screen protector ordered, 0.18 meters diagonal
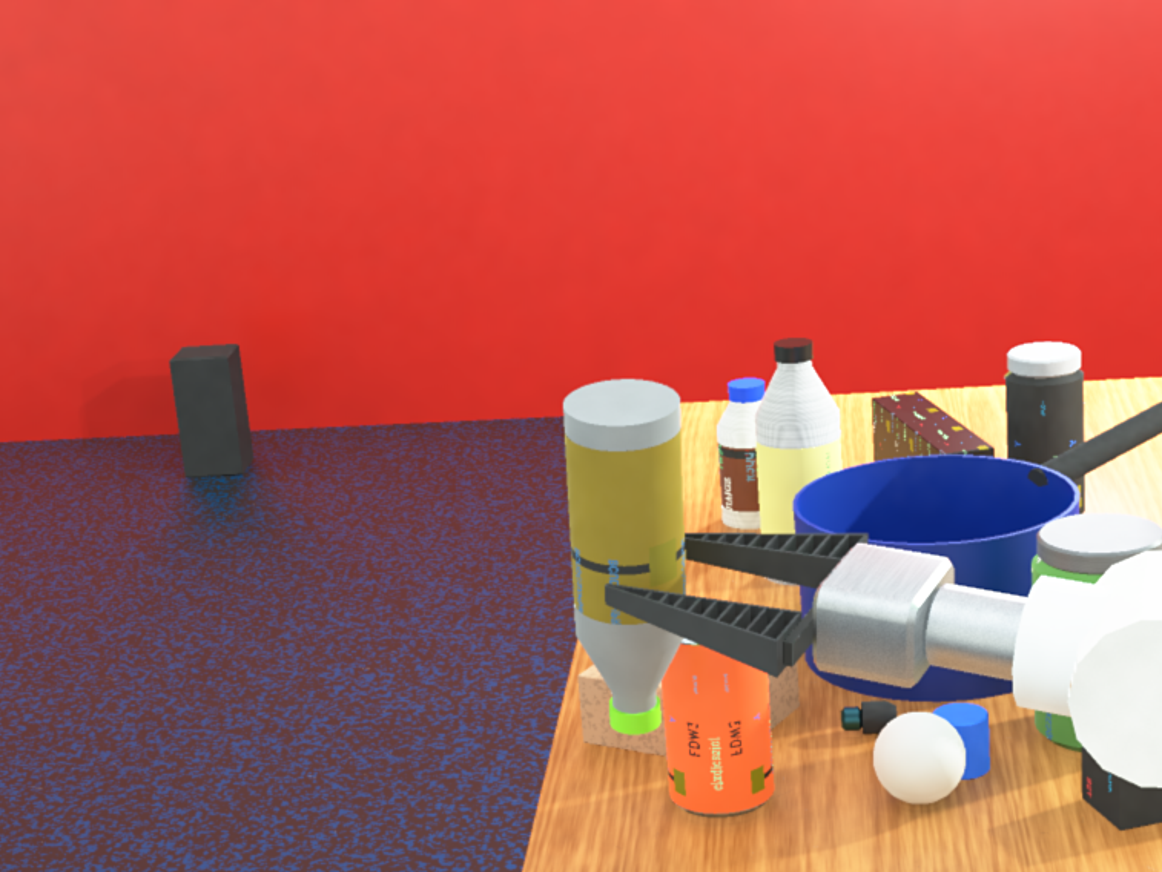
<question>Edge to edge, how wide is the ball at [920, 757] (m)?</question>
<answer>0.05 meters.</answer>
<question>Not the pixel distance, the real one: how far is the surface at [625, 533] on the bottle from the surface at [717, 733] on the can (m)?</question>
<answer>0.2 meters.</answer>
